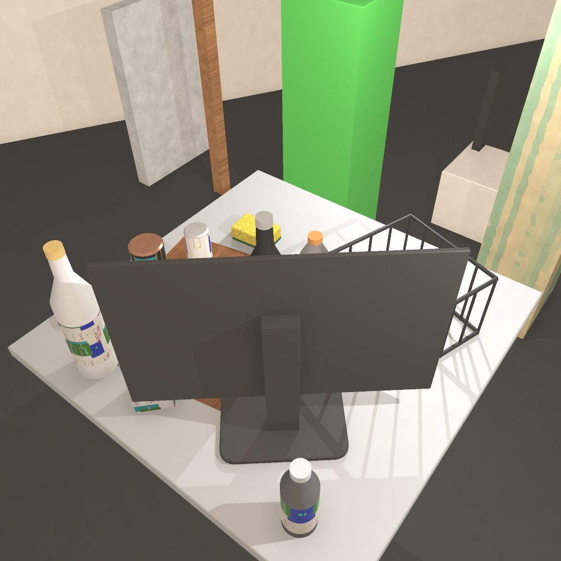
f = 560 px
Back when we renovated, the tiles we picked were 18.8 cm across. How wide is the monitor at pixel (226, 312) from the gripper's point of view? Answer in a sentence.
For the monitor at pixel (226, 312), the width is 50 cm.
